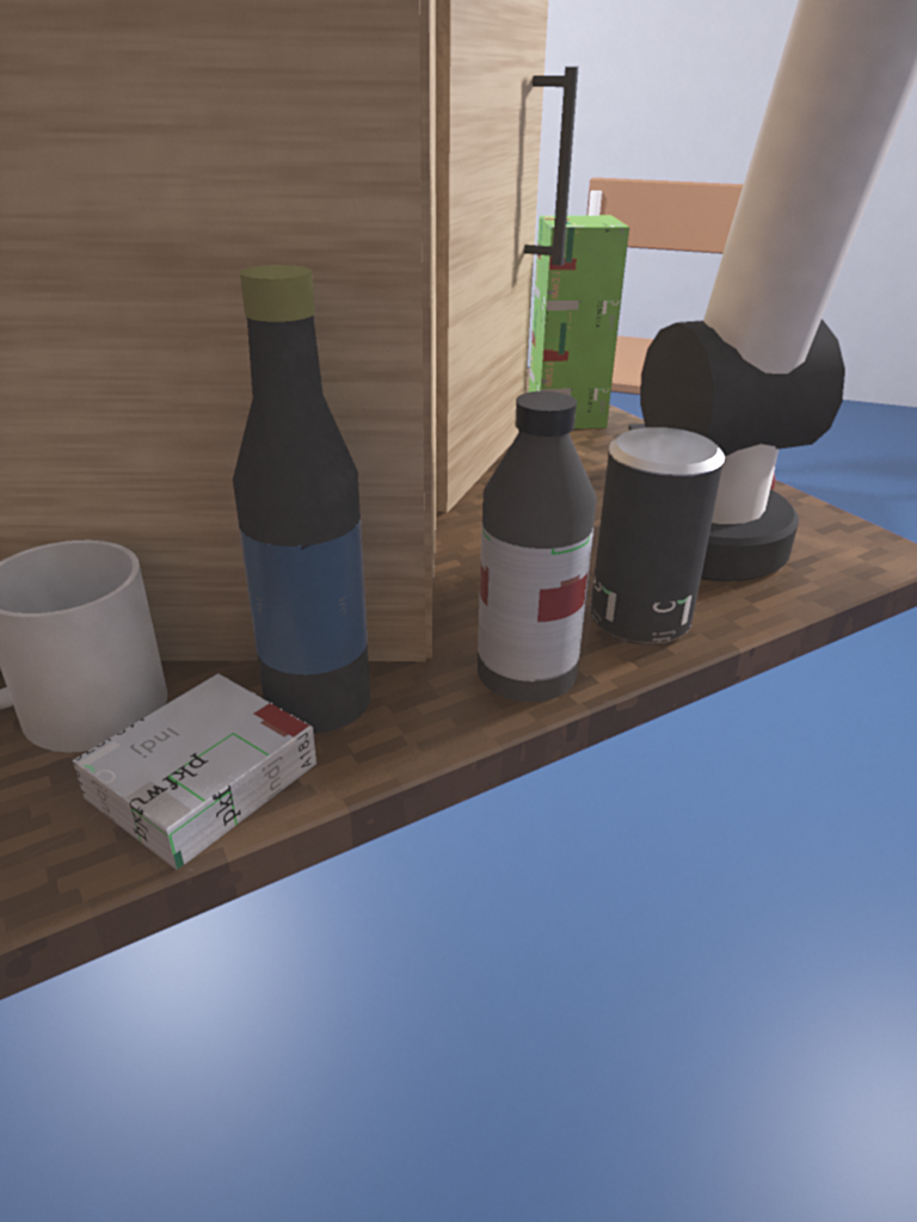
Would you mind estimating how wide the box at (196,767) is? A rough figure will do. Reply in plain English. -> Around 9 centimeters, I'd say.
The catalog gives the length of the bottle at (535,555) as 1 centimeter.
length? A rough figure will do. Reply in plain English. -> It looks closer to 17 centimeters, so I'd double-check that 1 centimeter.
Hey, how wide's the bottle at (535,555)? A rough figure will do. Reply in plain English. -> Around 6 centimeters across.
